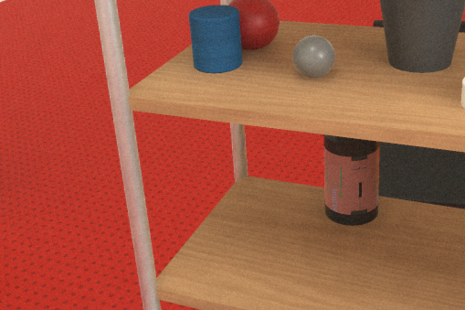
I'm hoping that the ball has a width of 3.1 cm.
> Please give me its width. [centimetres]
3.8
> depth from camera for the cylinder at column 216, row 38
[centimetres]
66.8
